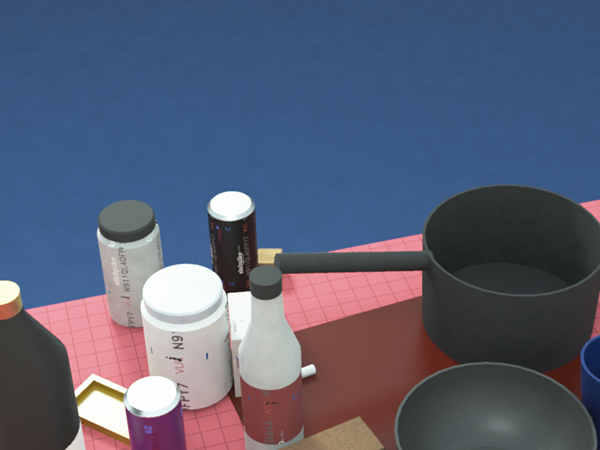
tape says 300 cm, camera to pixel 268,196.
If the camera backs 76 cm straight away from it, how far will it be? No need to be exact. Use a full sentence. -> That would be 376 cm.
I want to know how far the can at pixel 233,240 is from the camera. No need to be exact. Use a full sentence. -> The can at pixel 233,240 is at a depth of 141 cm.
